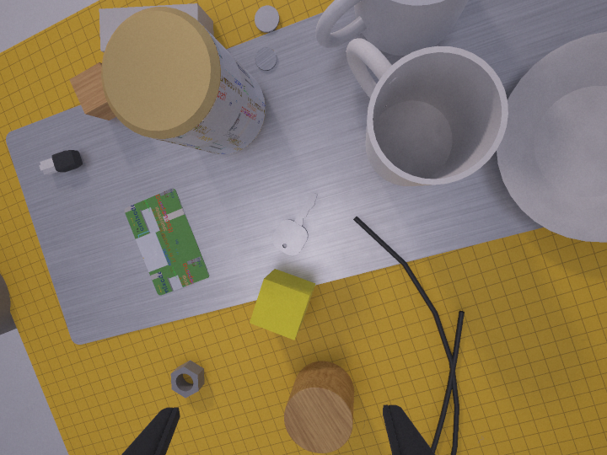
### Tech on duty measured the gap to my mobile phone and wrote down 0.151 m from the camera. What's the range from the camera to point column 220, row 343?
0.349 m

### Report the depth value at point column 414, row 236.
0.312 m

